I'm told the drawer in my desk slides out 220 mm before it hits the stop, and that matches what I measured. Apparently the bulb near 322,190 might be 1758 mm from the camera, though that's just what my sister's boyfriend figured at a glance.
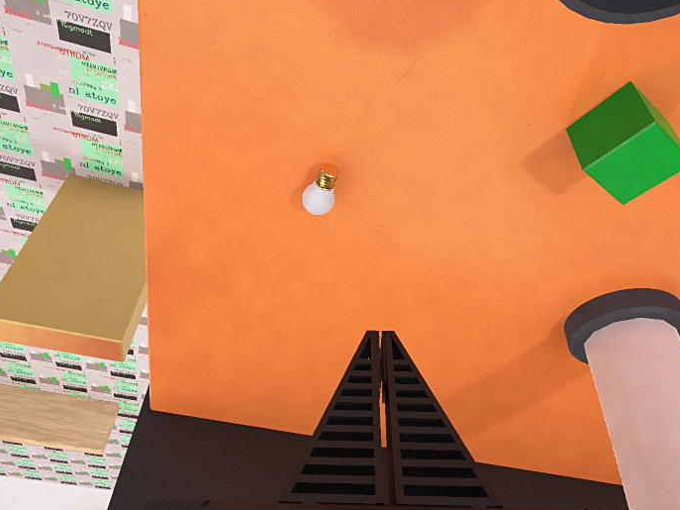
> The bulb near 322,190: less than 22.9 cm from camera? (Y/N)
N.
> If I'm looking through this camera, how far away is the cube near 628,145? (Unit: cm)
24.4 cm.
